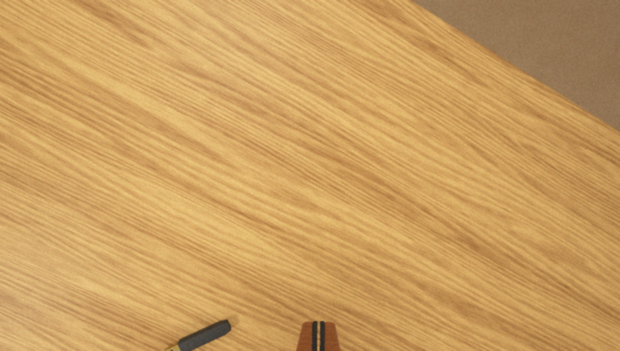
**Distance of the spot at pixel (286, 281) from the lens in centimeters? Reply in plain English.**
Maybe 40.1 cm.

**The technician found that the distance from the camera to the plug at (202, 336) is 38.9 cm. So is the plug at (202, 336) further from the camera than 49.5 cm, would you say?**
No

